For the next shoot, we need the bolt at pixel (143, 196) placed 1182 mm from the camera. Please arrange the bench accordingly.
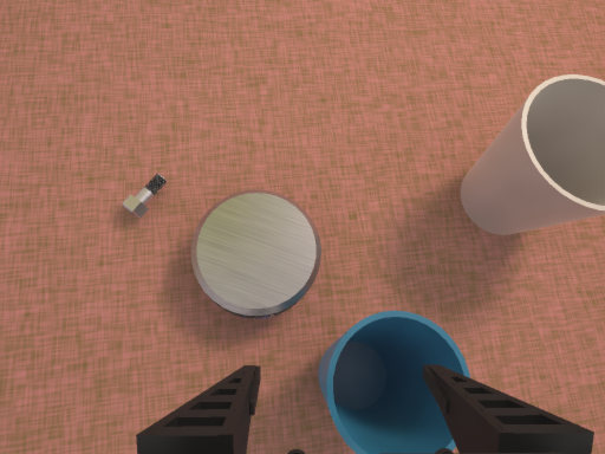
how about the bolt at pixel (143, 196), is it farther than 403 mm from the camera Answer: No.
